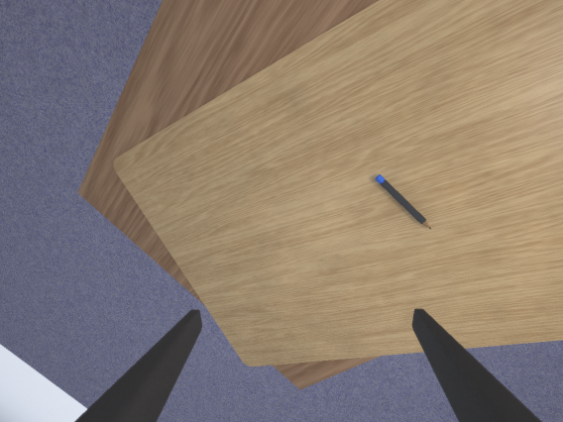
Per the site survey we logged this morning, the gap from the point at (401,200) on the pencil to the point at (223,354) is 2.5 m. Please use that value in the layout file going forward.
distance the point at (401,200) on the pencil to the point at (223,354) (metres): 2.5
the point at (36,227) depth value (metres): 2.515
